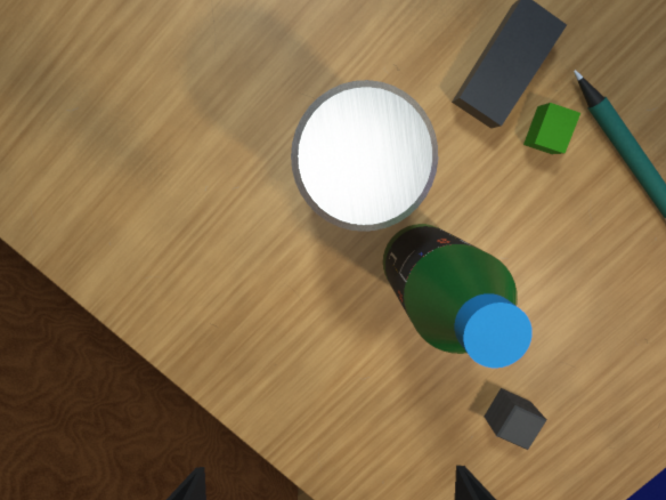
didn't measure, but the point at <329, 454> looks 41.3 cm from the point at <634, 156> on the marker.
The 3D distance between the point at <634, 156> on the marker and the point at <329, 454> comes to 33.6 cm.
